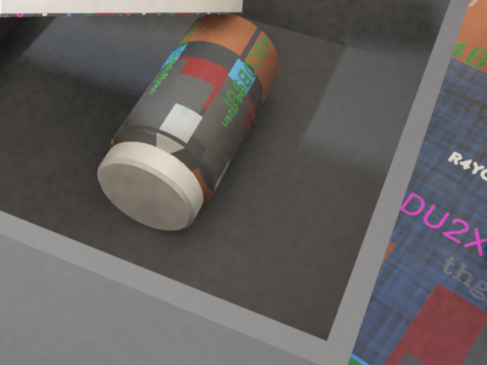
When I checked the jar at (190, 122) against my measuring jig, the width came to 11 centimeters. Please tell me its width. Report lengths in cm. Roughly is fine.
11 centimeters wide.
